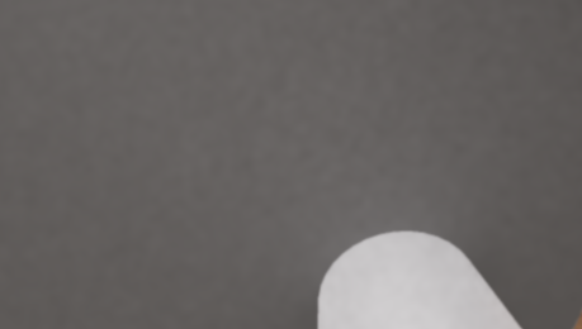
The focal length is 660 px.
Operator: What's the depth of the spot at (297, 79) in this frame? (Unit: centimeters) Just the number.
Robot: 16.6
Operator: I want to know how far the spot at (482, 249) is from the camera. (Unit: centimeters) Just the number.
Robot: 18.9
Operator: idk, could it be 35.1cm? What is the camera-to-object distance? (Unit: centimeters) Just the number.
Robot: 18.9
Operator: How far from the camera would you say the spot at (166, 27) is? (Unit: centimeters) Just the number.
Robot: 15.9
